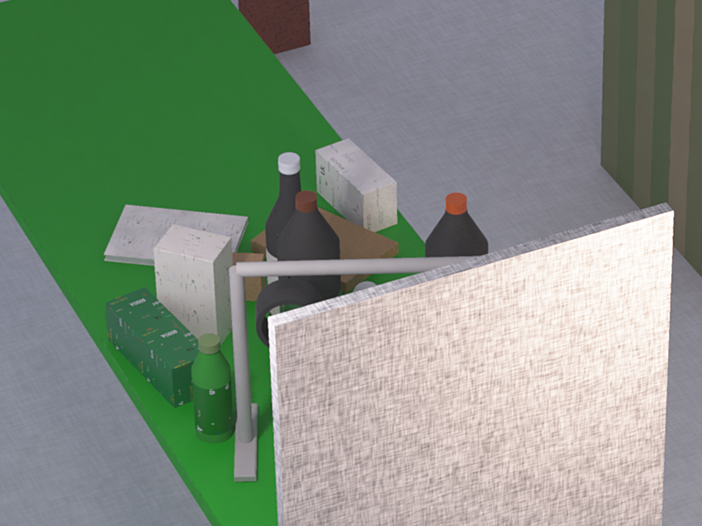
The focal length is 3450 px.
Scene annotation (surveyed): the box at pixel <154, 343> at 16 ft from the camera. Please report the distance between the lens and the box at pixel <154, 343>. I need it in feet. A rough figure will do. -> 16 ft
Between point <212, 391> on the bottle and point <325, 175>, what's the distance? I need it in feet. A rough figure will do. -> approx. 2 ft
